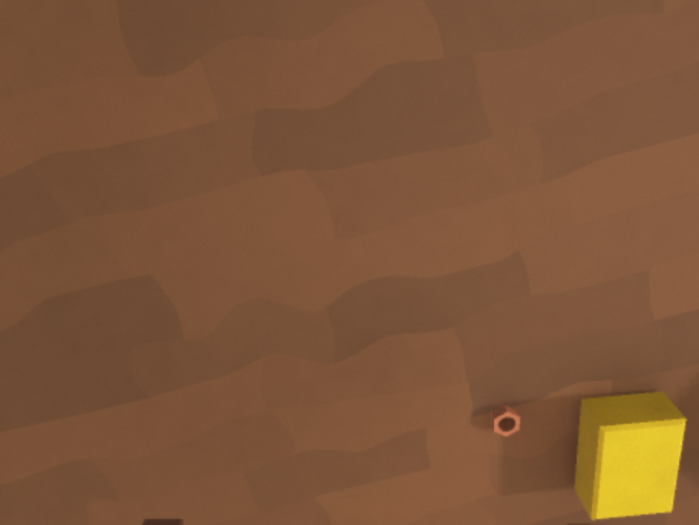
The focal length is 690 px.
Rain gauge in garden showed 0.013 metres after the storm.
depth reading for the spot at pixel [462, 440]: 0.263 metres
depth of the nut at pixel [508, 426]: 0.259 metres
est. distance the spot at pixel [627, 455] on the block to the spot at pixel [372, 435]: 0.092 metres
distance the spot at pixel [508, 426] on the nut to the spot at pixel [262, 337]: 0.099 metres
